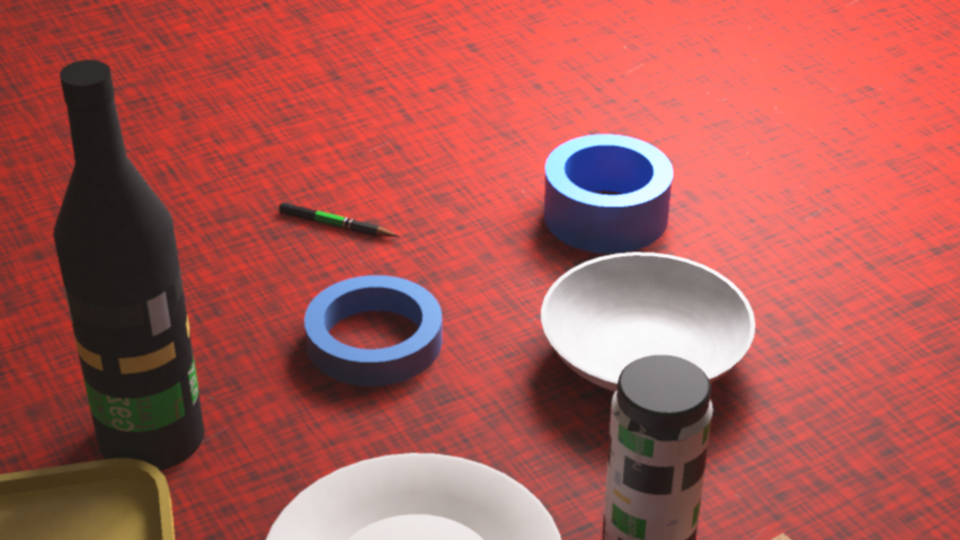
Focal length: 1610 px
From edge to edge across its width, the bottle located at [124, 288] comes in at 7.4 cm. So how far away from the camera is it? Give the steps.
Actual span ≈ 7.4 cm (as stated)
Opposite edges: (62, 277), (177, 254)
Apparent span = √((177 − 62)² + (277 − 254)²) = 117 px
Distance = focal length × actual span / apparent span = 1610 × 7.4 / 117 = 101.8 cm
